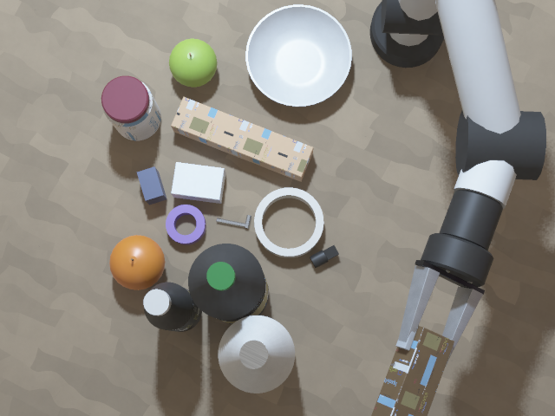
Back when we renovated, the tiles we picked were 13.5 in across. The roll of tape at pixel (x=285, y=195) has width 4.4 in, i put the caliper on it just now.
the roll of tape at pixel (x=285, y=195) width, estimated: 4.4 in.
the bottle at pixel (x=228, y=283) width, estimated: 3.9 in.
